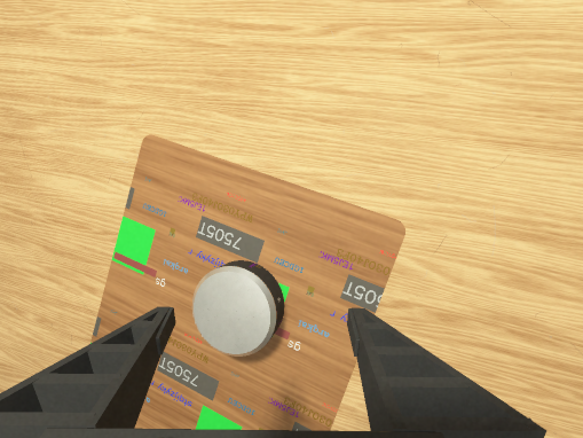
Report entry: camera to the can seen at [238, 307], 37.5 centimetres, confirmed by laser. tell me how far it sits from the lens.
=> In camera coordinates, the can seen at [238, 307] has a depth of 37.5 centimetres.
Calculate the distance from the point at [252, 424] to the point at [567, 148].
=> As the crow flies, the point at [252, 424] to the point at [567, 148] is 45 centimetres.
